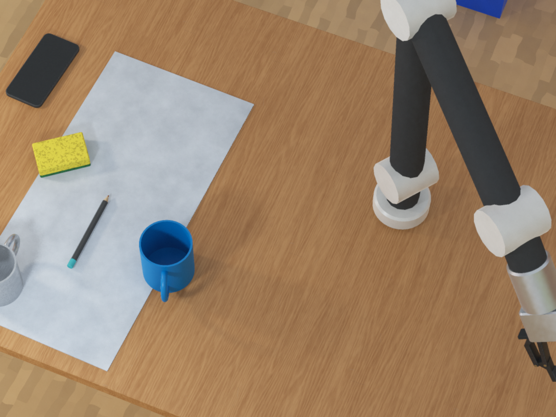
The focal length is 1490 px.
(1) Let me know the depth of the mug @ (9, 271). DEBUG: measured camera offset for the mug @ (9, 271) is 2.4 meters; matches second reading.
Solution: That's 2.4 meters.
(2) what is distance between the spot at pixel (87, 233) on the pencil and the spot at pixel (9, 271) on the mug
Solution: Straight line: 0.14 meters.
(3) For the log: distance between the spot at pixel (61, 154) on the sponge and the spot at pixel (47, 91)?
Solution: Straight line: 0.15 meters.
